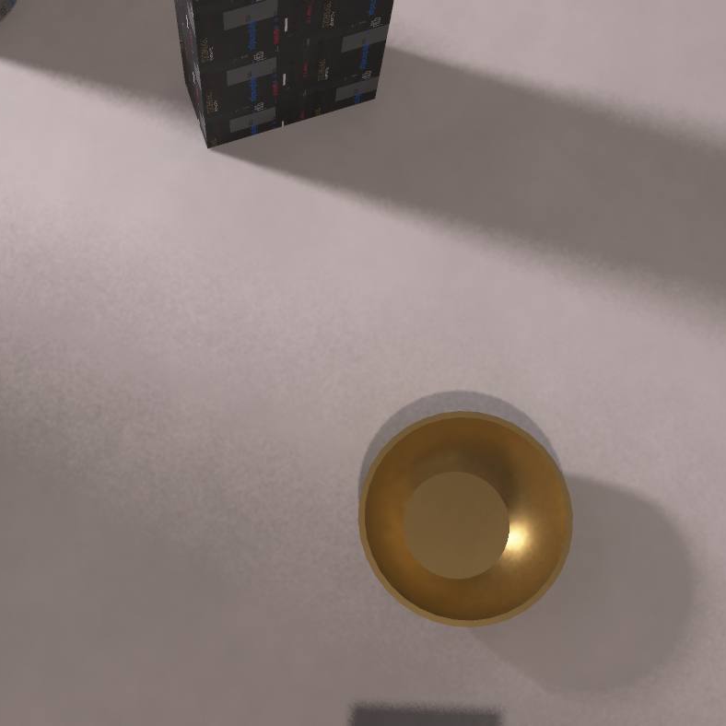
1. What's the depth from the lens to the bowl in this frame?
Estimated at 65.7 cm.
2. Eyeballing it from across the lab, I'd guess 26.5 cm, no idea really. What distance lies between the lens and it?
The camera is 65.7 cm from the bowl.
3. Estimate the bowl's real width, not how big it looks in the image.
I'd say 9.8 cm.
